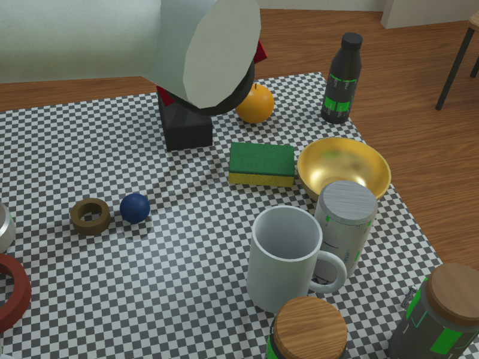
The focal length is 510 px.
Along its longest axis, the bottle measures 15.2 centimetres.
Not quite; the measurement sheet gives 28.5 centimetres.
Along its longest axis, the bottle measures 28.5 centimetres.
